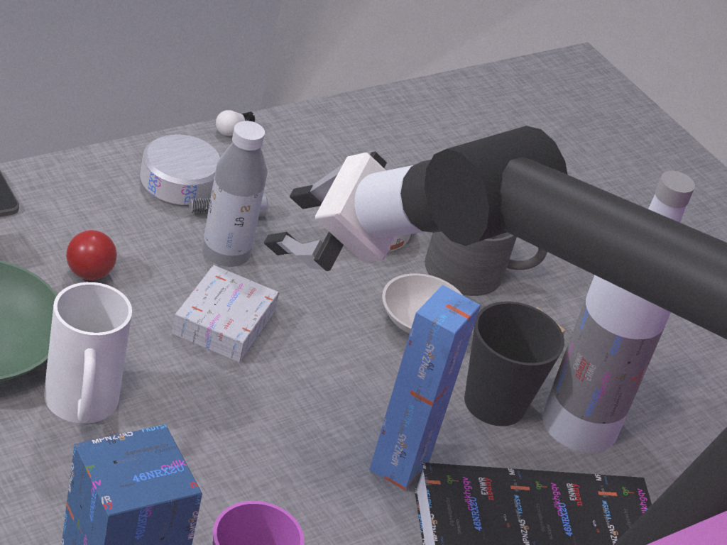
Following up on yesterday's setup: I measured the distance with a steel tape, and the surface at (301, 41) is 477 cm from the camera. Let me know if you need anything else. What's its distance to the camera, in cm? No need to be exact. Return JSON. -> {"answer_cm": 477}
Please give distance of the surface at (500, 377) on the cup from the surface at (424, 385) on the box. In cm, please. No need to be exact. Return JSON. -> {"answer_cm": 18}
